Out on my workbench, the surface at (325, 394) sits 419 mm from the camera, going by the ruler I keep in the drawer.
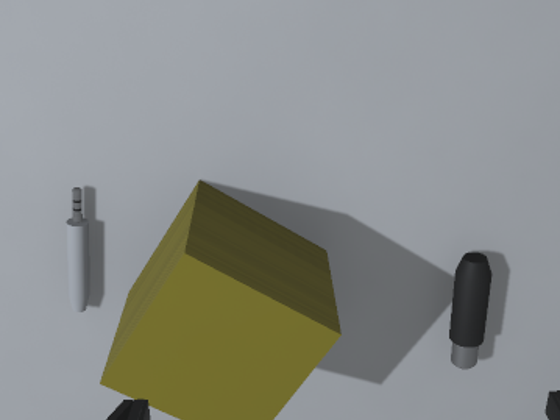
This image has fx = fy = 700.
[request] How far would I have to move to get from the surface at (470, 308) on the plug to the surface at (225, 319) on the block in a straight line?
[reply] 145 mm
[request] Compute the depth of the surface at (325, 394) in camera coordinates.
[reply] 419 mm
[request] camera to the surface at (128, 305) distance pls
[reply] 359 mm
